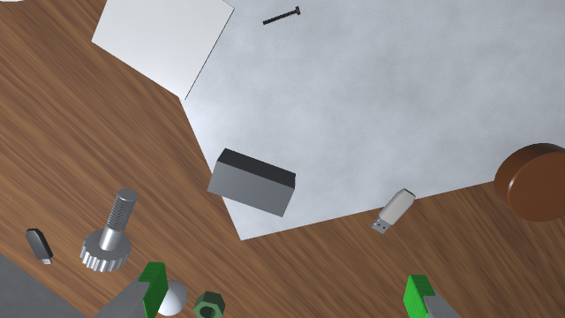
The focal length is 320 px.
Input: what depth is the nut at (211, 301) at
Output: It's about 30.8 cm away.
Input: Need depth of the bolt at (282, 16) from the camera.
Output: Close to 21.6 cm.
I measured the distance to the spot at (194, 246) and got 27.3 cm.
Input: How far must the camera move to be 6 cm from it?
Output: It works out to 21.3 cm.
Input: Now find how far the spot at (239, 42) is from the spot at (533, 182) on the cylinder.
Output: It comes to 21.6 cm.
